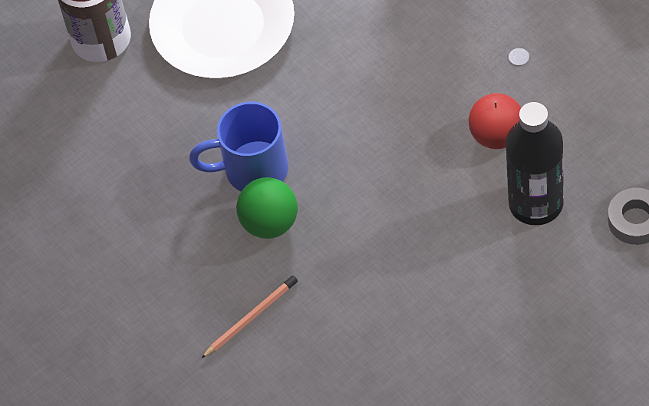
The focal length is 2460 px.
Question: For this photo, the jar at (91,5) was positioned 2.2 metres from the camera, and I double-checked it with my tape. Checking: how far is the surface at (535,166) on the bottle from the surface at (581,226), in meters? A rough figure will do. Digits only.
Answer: 0.1

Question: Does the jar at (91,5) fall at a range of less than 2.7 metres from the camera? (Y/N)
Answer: Y

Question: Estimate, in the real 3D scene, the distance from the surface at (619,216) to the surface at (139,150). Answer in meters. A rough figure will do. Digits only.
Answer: 0.4

